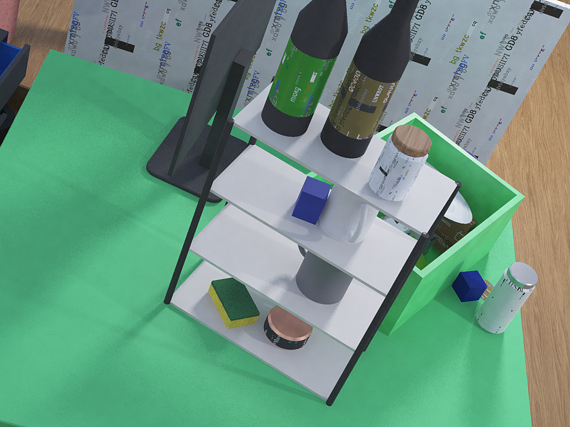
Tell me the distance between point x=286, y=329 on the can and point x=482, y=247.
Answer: Approx. 0.52 metres.
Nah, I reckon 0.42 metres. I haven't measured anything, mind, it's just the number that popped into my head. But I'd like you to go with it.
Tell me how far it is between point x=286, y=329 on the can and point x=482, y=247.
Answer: Approx. 0.52 metres.
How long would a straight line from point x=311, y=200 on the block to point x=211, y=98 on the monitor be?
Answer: Approx. 0.37 metres.
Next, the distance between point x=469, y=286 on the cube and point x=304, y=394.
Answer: Approx. 0.46 metres.
